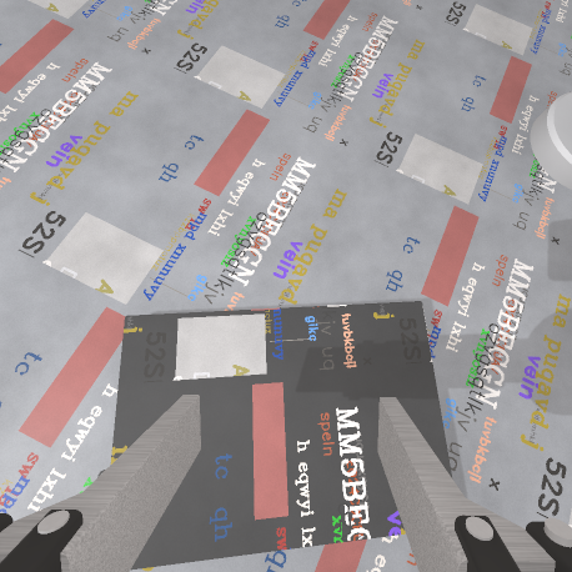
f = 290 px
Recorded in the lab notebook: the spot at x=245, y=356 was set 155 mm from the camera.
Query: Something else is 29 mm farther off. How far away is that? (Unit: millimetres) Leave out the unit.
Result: 184
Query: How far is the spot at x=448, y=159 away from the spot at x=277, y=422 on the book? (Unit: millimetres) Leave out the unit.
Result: 209
